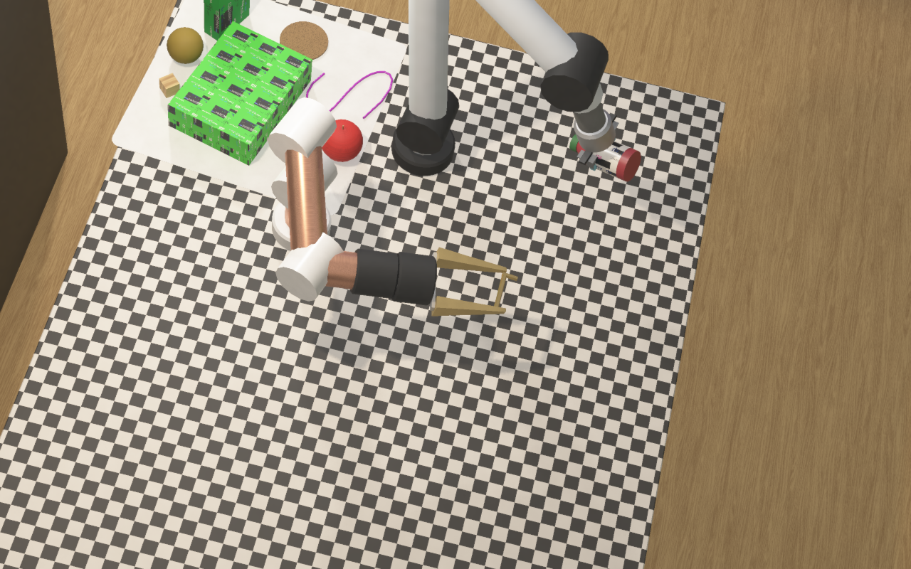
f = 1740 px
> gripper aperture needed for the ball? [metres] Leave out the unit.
0.06
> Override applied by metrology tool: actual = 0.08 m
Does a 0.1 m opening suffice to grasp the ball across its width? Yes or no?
Yes.
